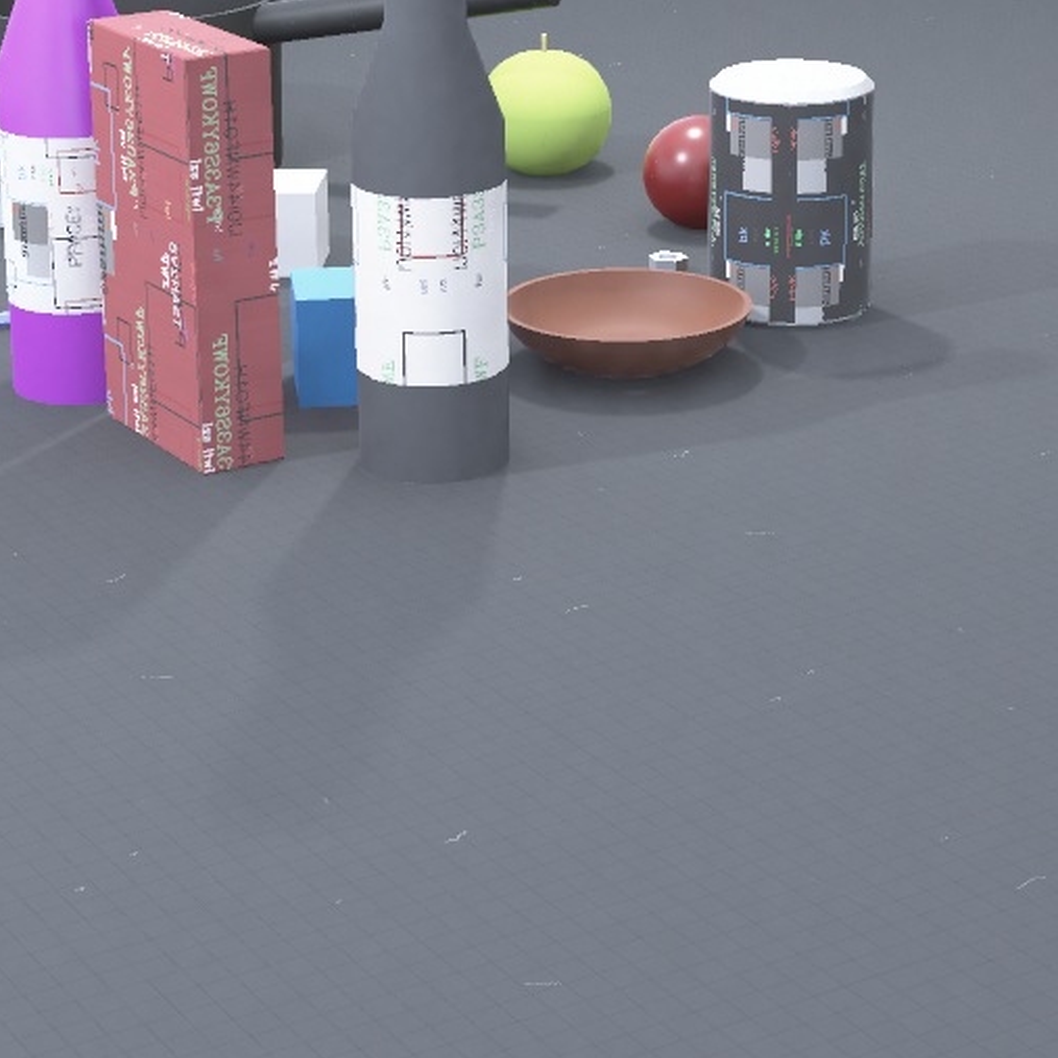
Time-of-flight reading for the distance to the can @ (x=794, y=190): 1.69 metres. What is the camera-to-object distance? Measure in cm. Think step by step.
Depth = 169.0 cm (as stated)
No estimate is needed, so the answer is 169.0 cm.
